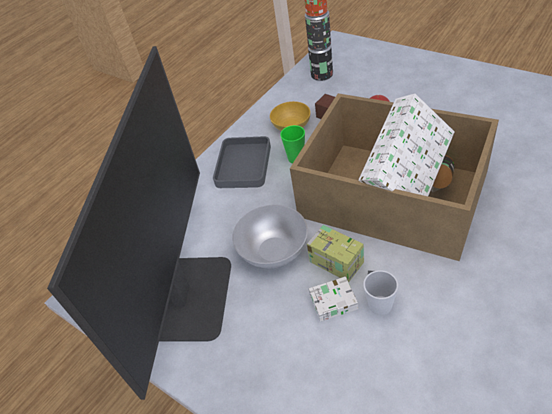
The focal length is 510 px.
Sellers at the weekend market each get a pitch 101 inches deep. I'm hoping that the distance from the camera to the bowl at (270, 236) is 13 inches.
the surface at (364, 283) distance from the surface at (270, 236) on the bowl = 12 inches
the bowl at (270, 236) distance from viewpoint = 50 inches
